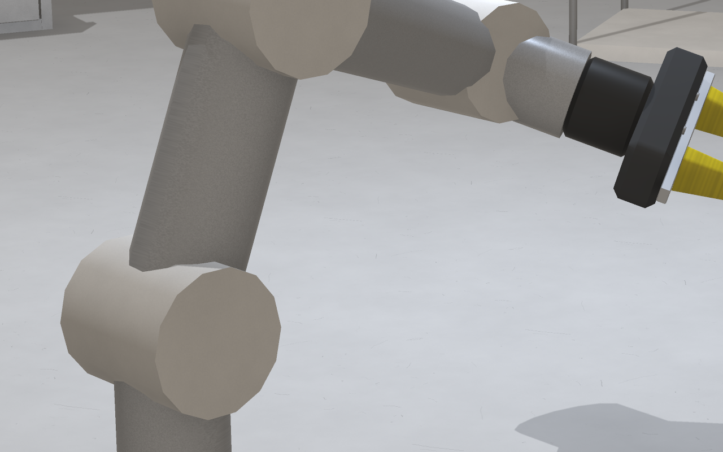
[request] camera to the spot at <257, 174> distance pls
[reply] It's about 1126 mm away.
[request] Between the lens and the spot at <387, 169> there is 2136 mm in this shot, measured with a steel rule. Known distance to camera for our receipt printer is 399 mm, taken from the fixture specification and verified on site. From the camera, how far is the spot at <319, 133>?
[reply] 2275 mm from the camera.
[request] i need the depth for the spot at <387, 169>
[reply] No need to estimate: it's 2136 mm.
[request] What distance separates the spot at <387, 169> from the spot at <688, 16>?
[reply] It comes to 714 mm.
